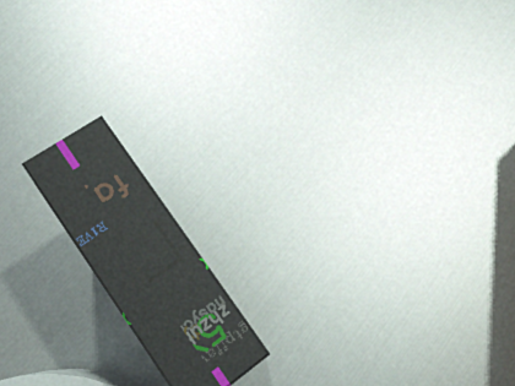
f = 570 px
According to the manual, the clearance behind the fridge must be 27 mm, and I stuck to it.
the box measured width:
25 mm
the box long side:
81 mm
